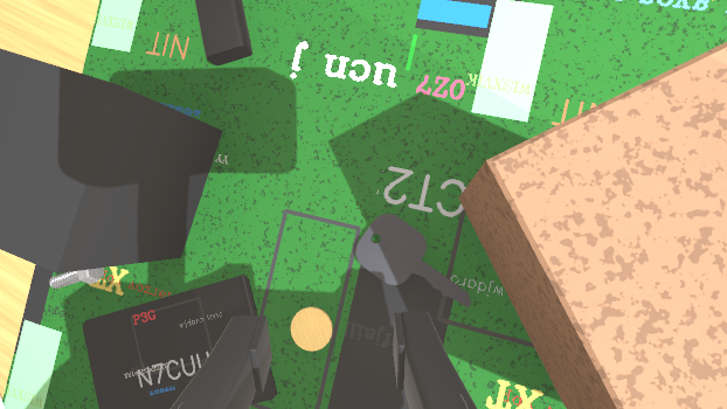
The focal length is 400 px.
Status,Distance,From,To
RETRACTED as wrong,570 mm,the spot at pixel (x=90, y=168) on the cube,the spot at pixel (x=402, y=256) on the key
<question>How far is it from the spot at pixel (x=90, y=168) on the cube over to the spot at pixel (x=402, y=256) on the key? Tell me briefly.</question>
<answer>About 111 mm.</answer>
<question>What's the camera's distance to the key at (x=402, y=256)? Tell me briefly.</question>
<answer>162 mm or so.</answer>
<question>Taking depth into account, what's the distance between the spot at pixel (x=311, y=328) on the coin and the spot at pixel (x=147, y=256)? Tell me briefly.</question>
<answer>Just about 72 mm.</answer>
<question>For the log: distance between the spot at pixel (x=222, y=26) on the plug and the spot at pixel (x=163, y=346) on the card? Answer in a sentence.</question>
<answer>The distance is about 144 mm.</answer>
